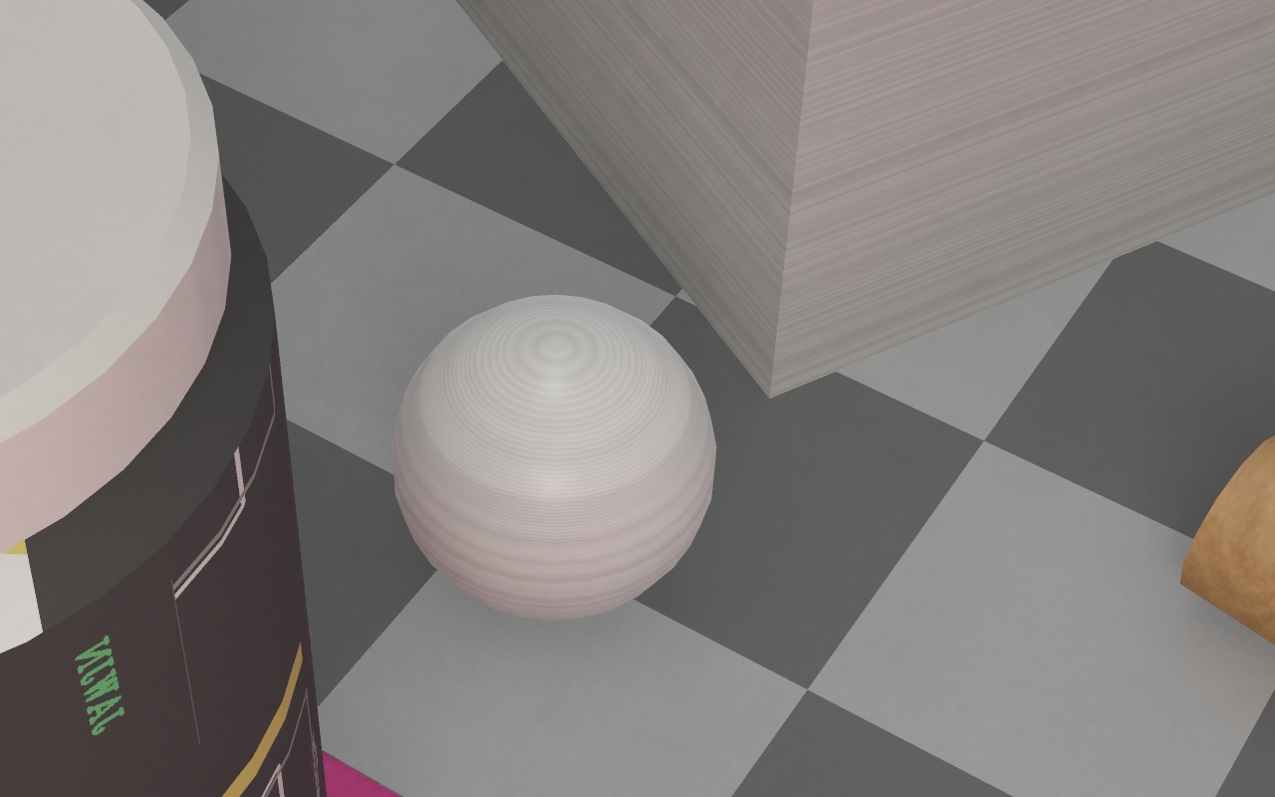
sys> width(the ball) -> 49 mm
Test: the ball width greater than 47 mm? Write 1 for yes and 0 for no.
1
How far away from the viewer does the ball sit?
The depth is 361 mm.
